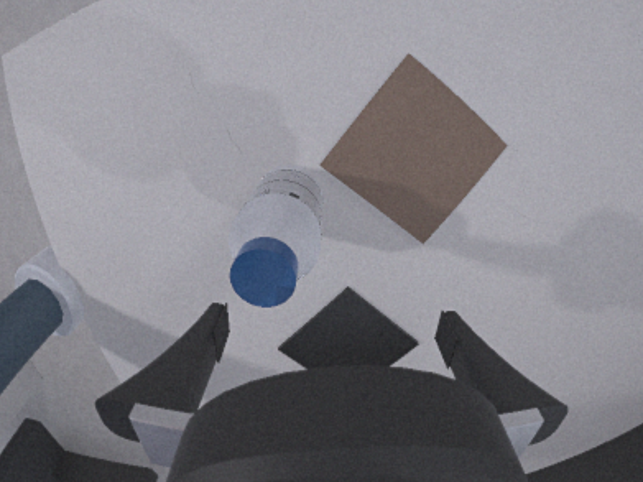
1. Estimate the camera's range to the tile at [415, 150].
24.7 cm
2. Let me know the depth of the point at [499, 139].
24.1 cm
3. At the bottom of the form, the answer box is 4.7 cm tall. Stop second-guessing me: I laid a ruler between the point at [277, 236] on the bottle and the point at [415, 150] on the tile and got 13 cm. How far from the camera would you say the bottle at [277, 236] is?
16.1 cm
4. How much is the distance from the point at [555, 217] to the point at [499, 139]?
9.1 cm
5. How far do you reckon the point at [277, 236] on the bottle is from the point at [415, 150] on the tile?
13 cm
